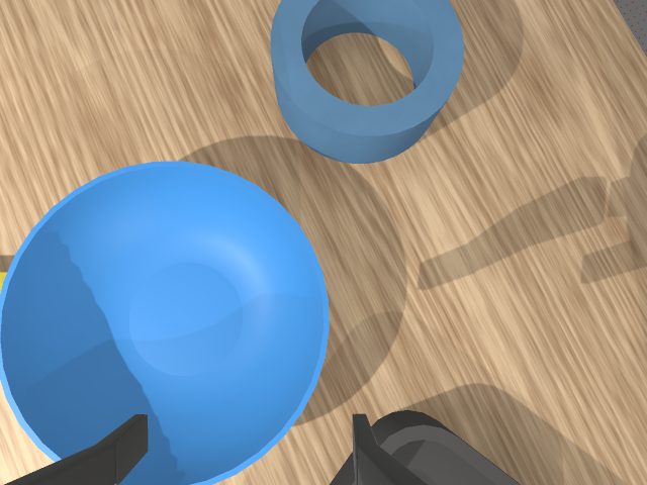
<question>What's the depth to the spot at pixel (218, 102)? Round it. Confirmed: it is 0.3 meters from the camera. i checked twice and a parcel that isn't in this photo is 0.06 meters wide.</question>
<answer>0.3 meters</answer>
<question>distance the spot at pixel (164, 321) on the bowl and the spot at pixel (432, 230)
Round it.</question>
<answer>0.17 meters</answer>
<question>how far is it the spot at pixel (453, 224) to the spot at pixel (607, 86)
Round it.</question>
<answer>0.15 meters</answer>
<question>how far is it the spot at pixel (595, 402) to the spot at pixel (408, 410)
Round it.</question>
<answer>0.12 meters</answer>
